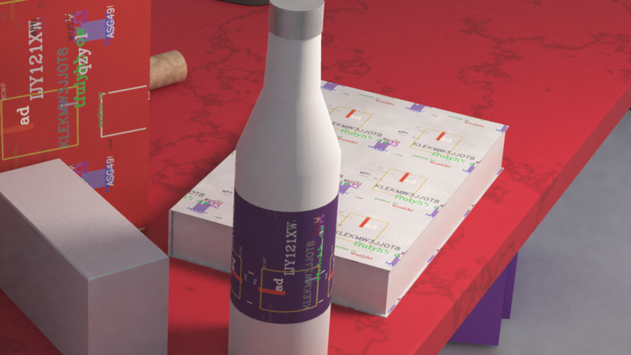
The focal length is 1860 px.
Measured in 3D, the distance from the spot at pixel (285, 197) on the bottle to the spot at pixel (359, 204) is 18.5 centimeters.
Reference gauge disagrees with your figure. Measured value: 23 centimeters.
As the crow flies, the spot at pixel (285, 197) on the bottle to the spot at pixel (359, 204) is 23 centimeters.
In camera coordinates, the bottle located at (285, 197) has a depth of 128.9 centimeters.
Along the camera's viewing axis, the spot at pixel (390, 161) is 157.9 centimeters out.
